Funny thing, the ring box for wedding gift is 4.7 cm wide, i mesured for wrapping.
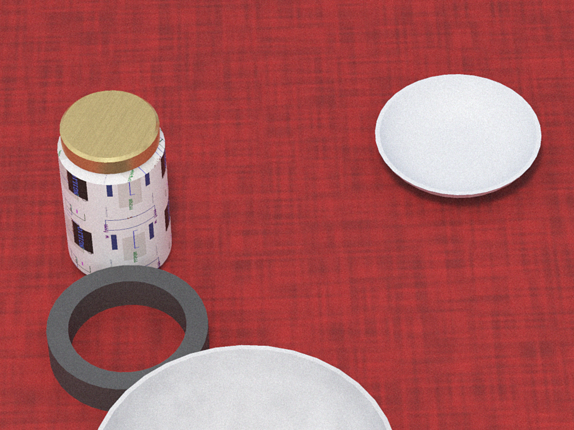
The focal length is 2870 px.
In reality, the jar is 7 cm wide.
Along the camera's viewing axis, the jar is 182 cm out.
